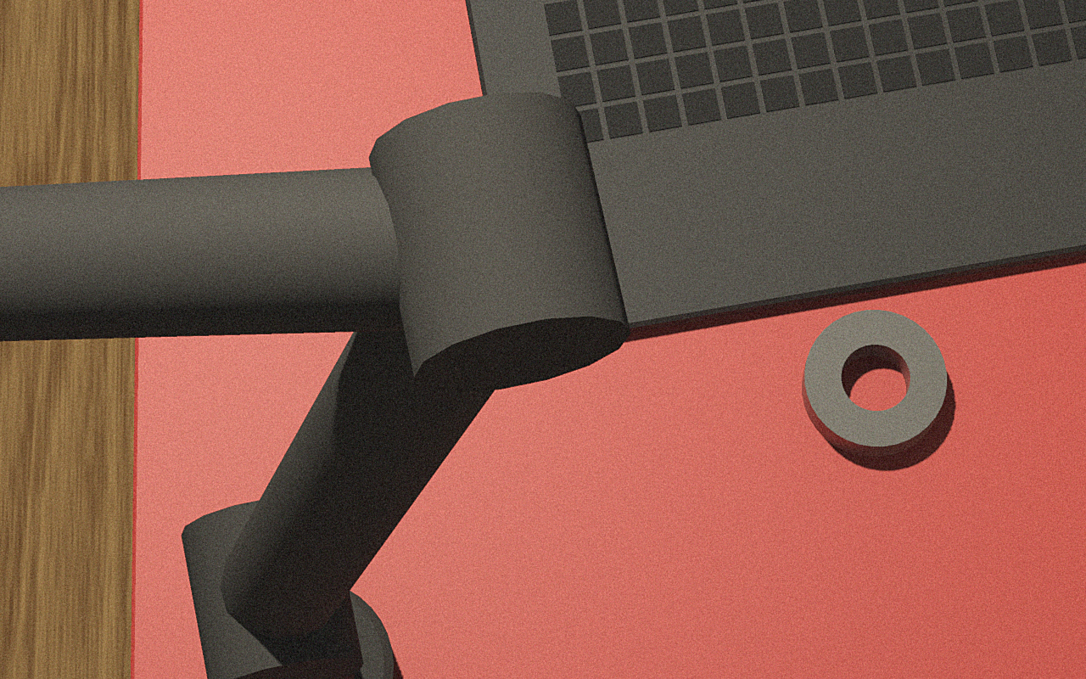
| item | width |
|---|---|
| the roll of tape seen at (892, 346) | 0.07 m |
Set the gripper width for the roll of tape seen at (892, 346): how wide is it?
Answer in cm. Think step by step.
True span ≈ 7.0 cm (as stated)
No estimate is needed, so the answer is 7.0 cm.
